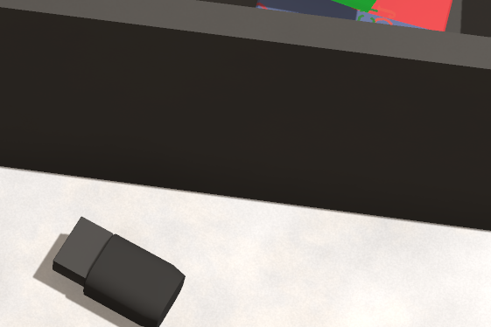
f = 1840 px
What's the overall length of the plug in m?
0.047

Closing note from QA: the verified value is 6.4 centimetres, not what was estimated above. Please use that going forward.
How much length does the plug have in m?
0.064

